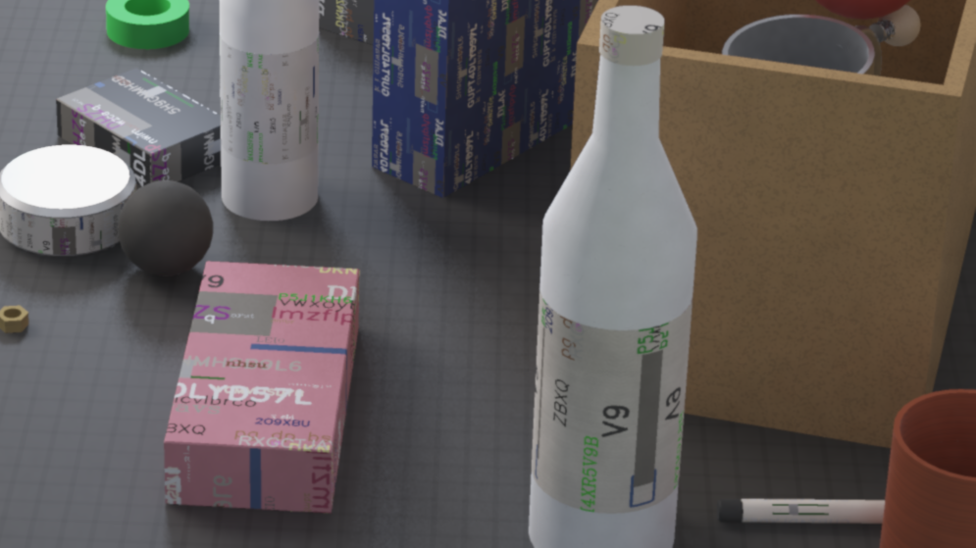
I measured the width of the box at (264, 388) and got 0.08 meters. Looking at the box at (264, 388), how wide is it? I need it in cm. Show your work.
Physical span = 8.0 cm (as stated)
There's nothing to calculate: the width is 8.0 cm.
